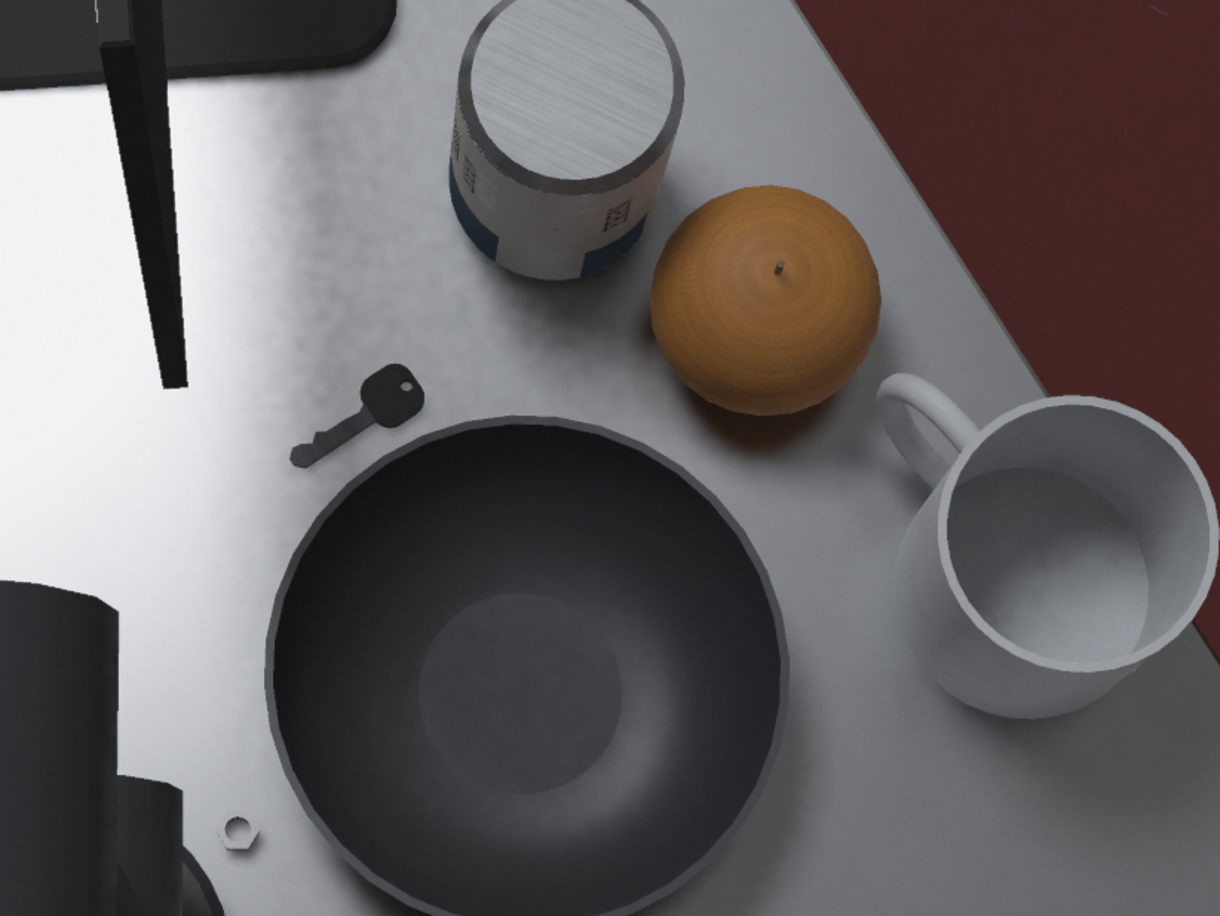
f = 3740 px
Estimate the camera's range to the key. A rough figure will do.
1.3 m.

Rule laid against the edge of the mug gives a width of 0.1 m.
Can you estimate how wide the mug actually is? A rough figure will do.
According to the information above, 0.1 m.

